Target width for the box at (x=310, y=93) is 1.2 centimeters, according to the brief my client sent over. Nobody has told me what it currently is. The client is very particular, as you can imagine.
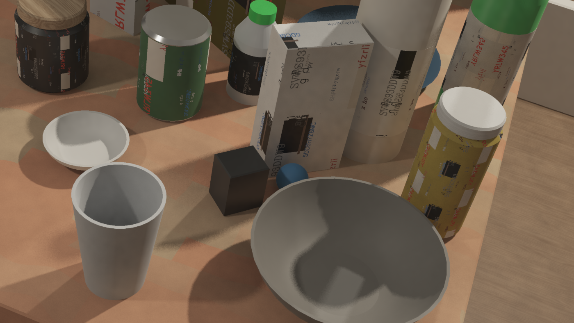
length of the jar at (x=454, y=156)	13.6 centimeters
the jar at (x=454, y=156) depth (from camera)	79.6 centimeters
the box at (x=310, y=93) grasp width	10 centimeters
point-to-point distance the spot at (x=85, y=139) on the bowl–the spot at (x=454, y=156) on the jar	38.1 centimeters
